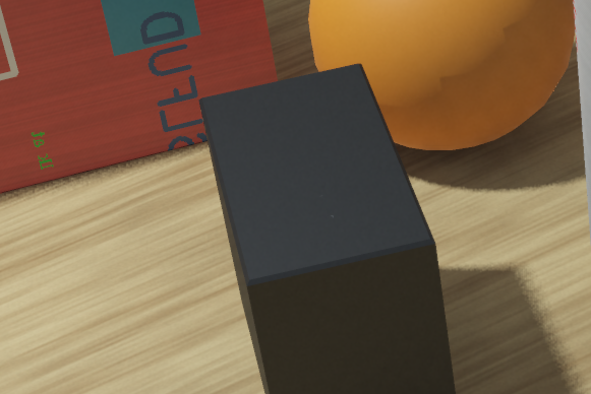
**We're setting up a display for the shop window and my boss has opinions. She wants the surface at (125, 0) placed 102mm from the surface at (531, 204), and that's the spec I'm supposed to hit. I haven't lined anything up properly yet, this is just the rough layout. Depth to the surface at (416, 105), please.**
462mm

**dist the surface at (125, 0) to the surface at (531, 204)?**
117mm

